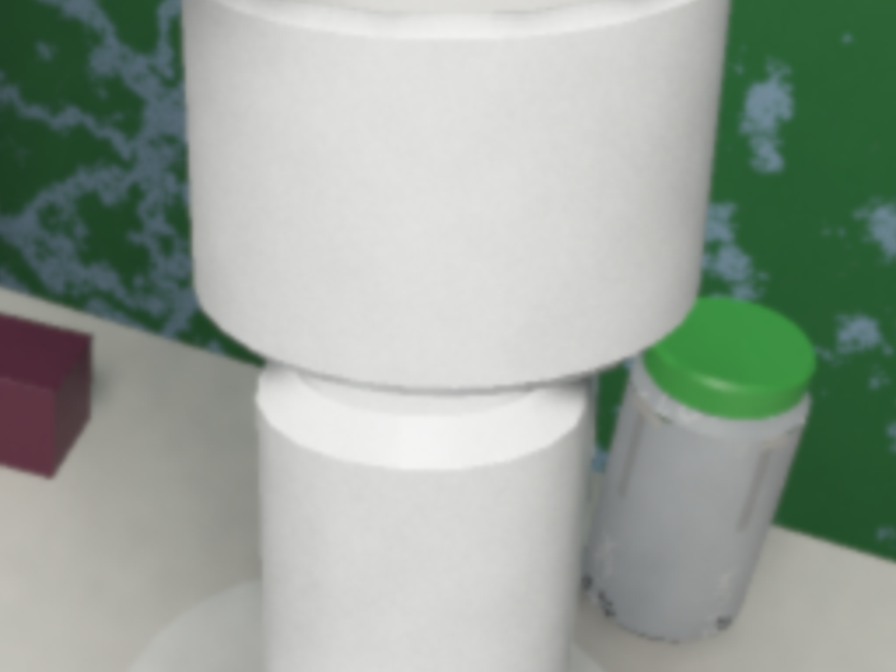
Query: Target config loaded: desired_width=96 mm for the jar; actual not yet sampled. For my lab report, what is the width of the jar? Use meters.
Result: 0.061 m.
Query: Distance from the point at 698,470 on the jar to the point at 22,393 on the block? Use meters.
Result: 0.265 m.
